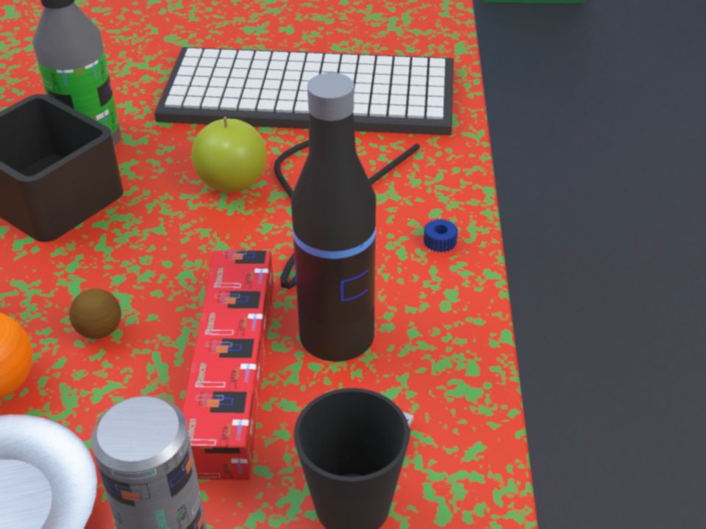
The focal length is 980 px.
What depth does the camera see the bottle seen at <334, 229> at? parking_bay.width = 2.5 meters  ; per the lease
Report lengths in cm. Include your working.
Physical size ~ 5.8 cm
Endpoints: (292, 217), (375, 217)
Size in pixels = 375 - 292 = 83 px
Depth = focal length * physical size / size in pixels = 980 * 5.8 / 83 = 68.5 cm
